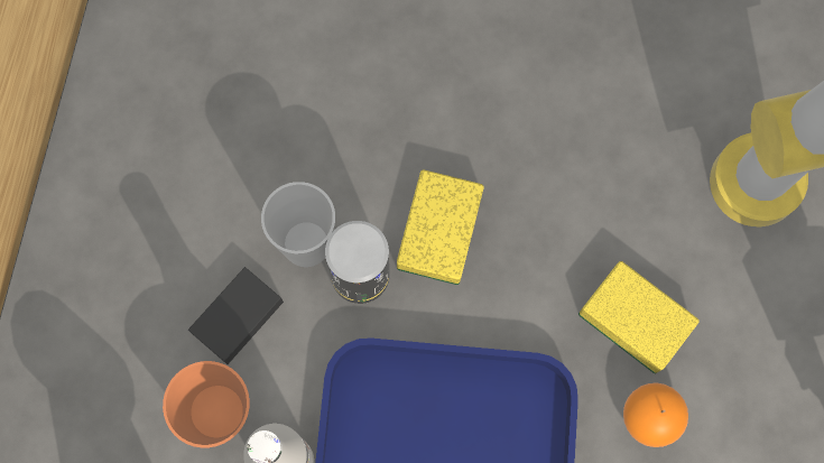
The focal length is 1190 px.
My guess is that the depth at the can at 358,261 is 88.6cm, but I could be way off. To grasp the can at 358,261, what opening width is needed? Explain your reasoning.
Depth ≈ 122.5 cm
Edge pixels: (328, 263), (388, 261)
Size in pixels = √((388 − 328)² + (263 − 261)²) = 60 px
Actual size = depth × size in pixels / focal length = 122.5 × 60 / 1190 = 6.2 cm
